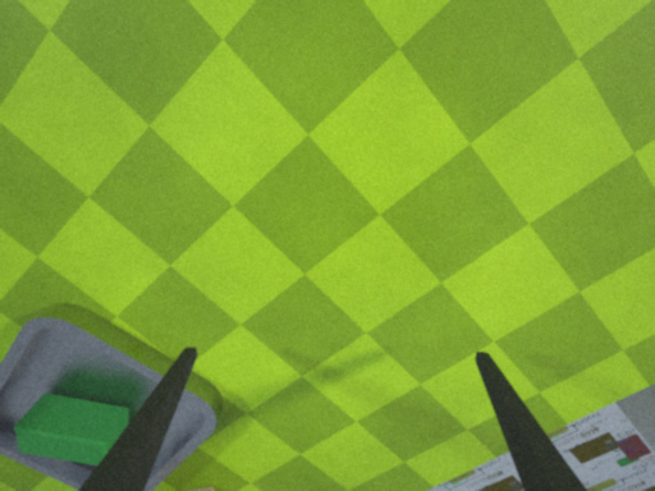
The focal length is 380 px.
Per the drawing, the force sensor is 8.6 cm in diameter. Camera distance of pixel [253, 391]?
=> The camera is separated from pixel [253, 391] by 18.2 cm.
